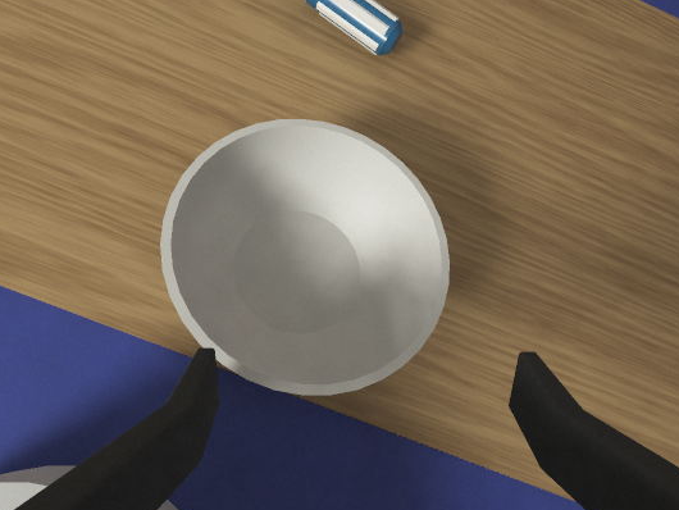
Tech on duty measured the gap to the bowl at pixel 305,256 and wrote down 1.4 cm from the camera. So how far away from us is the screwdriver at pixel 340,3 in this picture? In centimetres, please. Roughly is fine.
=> 21 cm.
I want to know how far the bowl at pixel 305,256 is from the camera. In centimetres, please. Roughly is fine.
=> It looks closer to 18 cm, so I'd double-check that 1.4 cm.
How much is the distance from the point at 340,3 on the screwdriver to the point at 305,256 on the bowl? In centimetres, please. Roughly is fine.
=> 12 cm.
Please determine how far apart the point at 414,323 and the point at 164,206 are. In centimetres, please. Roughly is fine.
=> 10 cm.
